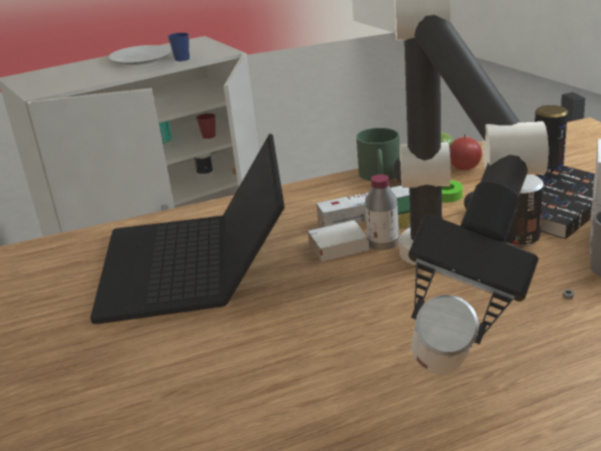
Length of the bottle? About 133 mm.
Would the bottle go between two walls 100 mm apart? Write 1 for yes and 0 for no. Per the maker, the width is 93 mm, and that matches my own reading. 1
